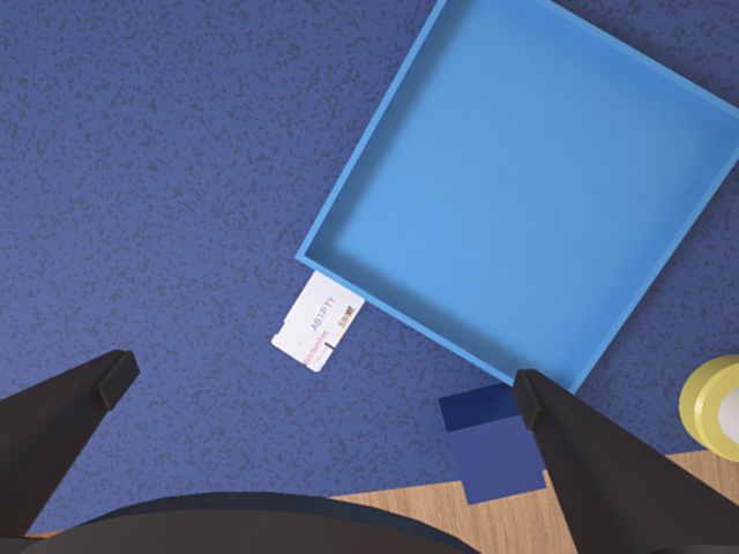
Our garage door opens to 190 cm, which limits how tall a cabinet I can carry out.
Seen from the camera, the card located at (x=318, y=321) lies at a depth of 34.8 cm.
